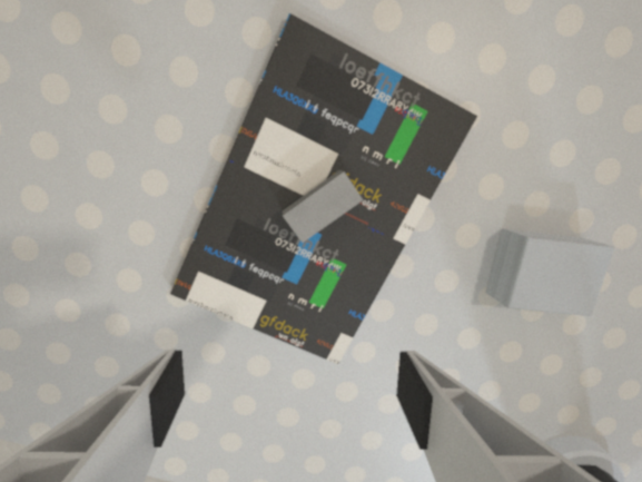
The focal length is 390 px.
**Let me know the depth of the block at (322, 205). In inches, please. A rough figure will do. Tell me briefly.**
Somewhere near 10 in.

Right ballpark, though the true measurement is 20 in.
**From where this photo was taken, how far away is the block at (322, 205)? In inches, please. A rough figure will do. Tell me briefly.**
Depth: 20 in.

